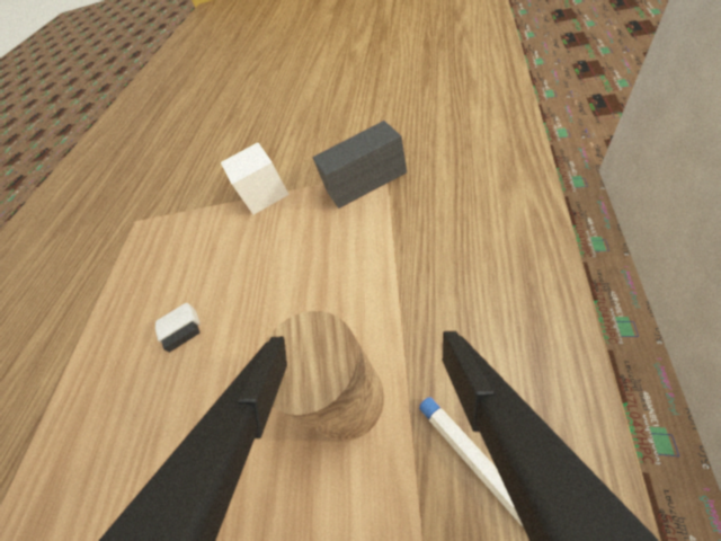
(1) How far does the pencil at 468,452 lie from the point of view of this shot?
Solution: 0.178 metres
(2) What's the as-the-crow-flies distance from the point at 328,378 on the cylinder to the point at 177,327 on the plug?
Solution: 0.167 metres
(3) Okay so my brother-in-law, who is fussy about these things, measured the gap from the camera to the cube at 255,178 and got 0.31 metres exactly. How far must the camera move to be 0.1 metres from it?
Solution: 0.21 metres
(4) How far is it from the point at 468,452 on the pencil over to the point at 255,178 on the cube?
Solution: 0.265 metres
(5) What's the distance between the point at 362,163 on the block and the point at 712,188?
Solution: 0.7 metres
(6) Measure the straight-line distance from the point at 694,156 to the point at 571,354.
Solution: 0.726 metres
